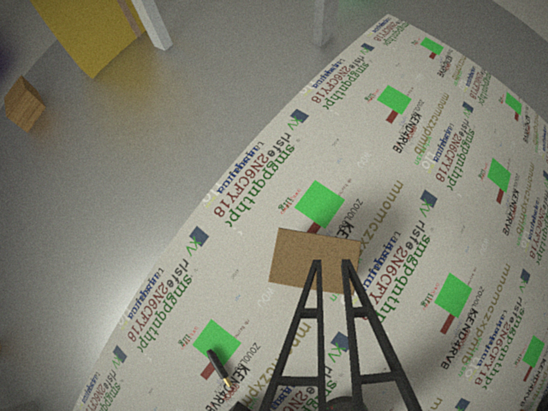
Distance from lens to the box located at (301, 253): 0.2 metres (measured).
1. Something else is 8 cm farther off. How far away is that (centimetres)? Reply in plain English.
It works out to 28 cm.
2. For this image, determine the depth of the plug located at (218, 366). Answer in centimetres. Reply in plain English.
Along the camera's viewing axis, the plug located at (218, 366) is 24 cm out.
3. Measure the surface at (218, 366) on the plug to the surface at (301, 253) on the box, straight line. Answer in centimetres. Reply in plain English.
Between the surface at (218, 366) on the plug and the surface at (301, 253) on the box, the distance is 16.7 cm.
